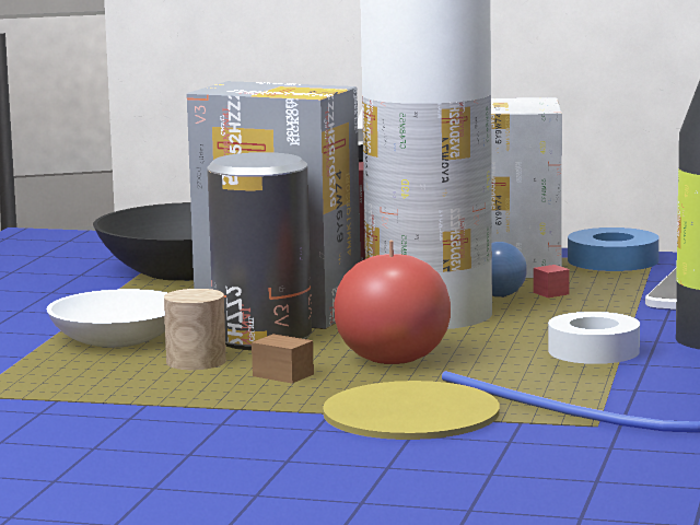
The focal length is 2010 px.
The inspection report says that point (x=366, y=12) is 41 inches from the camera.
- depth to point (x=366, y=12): 41 inches.
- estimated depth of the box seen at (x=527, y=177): 45 inches.
